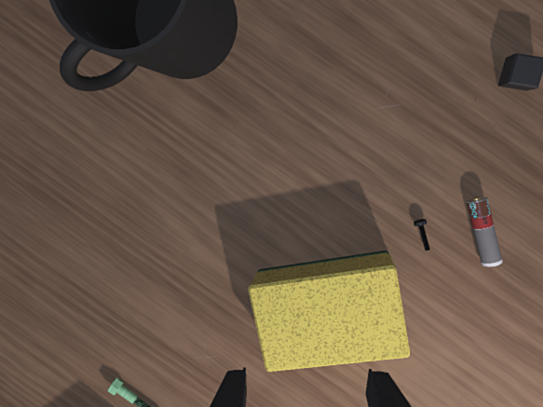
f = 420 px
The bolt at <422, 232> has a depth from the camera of 32.1 cm.
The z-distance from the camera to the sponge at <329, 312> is 30.6 cm.
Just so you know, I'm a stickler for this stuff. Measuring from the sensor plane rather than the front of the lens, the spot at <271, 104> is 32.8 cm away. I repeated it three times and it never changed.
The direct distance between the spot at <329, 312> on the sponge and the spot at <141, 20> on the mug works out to 26.4 cm.
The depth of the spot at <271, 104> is 32.8 cm.
